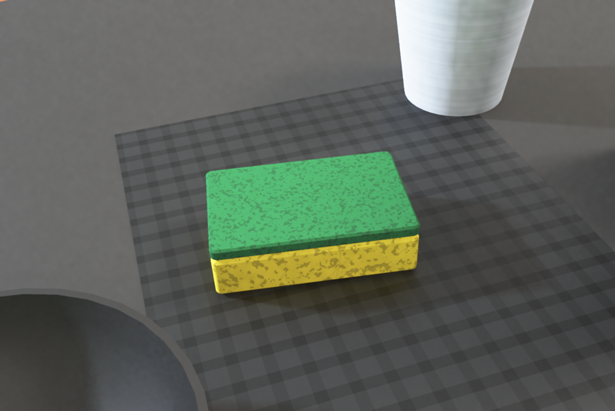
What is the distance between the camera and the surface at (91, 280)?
0.323 m
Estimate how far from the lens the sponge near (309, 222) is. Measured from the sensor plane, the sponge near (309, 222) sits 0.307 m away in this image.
0.307 m
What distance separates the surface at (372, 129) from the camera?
0.414 m
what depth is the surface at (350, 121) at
0.422 m
